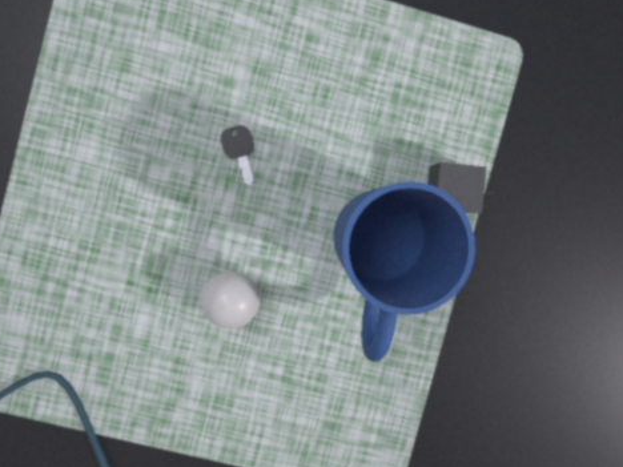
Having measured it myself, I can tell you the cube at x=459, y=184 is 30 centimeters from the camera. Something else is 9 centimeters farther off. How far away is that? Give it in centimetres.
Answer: 39
